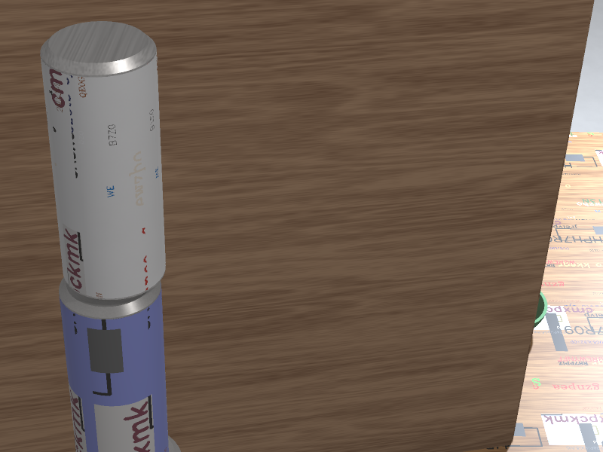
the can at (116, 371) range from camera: 606mm
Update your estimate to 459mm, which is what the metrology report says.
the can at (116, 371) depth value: 459mm
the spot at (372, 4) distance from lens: 542mm
